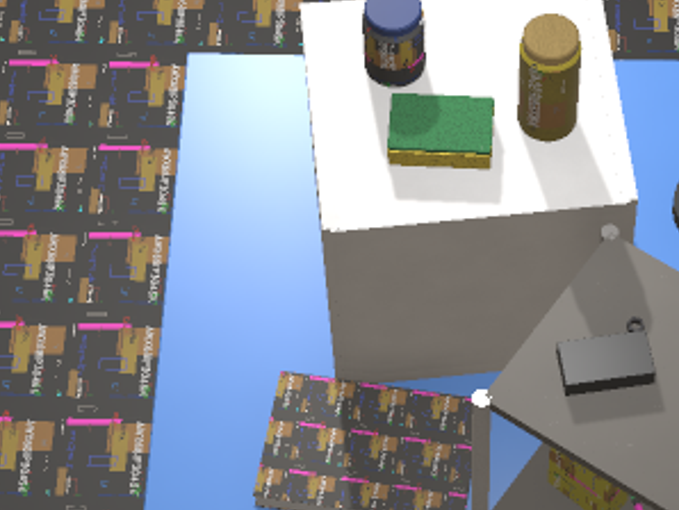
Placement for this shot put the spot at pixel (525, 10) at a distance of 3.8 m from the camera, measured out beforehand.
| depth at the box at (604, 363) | 3.49 m. |
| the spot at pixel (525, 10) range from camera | 3.8 m. |
